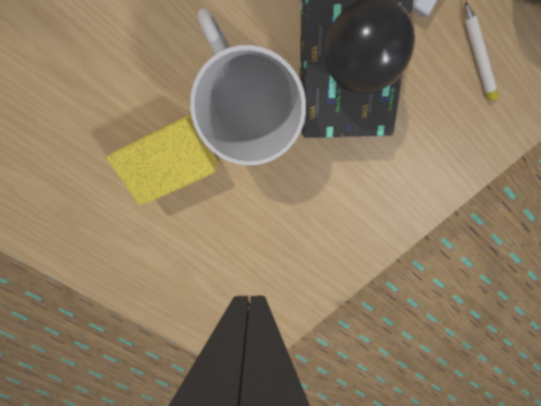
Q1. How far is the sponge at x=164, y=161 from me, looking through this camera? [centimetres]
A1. It's 30.9 centimeters away.

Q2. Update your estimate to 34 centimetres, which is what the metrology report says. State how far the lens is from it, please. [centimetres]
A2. Depth: 34 centimeters.

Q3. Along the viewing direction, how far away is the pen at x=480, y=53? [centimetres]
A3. 33.4 centimeters from the camera.

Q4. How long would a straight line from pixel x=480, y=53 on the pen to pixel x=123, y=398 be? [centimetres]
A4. 263.8 centimeters

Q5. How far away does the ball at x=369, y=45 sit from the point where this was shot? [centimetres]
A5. It's 22.5 centimeters away.

